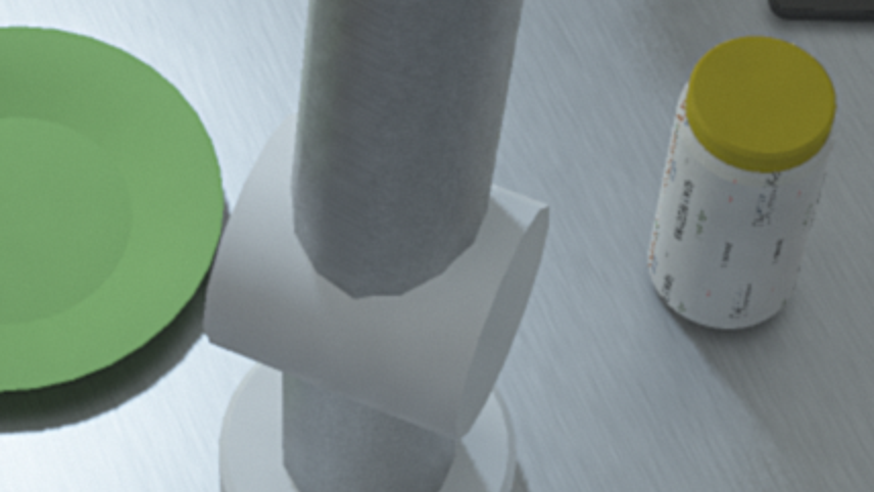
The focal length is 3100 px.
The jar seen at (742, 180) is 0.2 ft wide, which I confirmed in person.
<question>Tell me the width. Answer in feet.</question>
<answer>0.2</answer>
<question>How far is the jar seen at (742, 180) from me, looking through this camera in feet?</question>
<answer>3.9</answer>
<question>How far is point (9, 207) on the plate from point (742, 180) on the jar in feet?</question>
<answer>1</answer>
